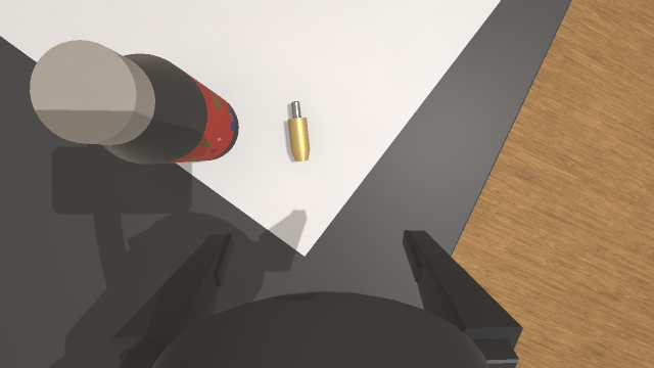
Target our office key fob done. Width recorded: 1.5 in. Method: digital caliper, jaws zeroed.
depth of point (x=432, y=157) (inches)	9.3
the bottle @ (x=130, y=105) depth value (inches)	4
